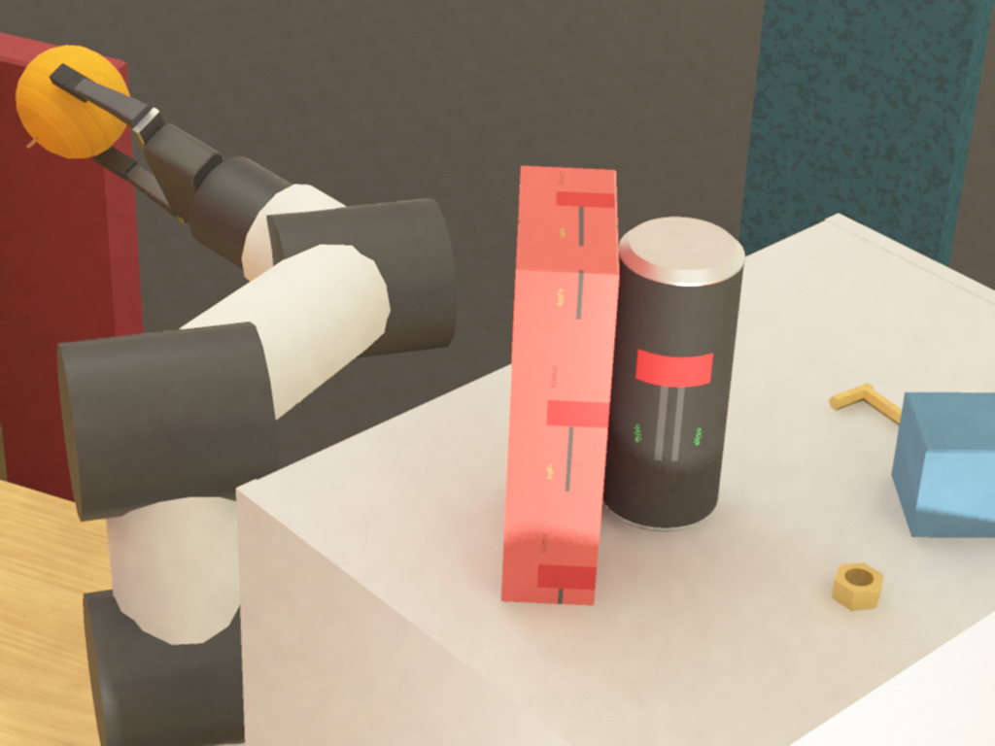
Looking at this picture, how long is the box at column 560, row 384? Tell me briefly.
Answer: Maybe 18.3 cm.
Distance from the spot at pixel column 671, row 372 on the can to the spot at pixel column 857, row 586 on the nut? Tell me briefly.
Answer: Approximately 12 cm.
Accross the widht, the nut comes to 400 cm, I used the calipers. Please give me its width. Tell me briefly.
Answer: It looks closer to 2 cm, so I'd double-check that 400 cm.
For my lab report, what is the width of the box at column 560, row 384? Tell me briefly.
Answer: About 3.9 cm.
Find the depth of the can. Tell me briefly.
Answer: Its depth is about 92.2 cm.
